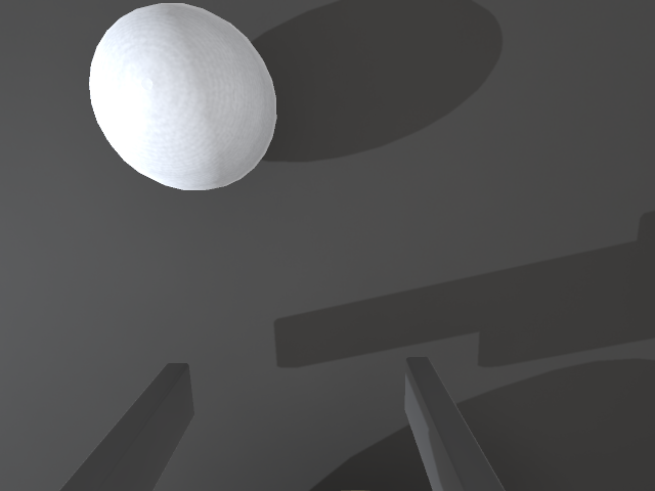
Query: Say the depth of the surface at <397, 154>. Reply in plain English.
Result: The distance between the lens and the surface at <397, 154> is 11 cm.
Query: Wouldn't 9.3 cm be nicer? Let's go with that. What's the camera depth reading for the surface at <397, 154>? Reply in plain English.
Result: The distance between the lens and the surface at <397, 154> is 11 cm.
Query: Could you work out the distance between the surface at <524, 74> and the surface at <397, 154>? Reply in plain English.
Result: Taking depth into account, the surface at <524, 74> and the surface at <397, 154> are 4.4 cm apart.
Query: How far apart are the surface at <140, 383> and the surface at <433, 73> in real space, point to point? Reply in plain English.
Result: The distance from the surface at <140, 383> to the surface at <433, 73> is 14.8 cm.
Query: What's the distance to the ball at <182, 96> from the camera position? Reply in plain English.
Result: The distance between the lens and the ball at <182, 96> is 6.8 cm.
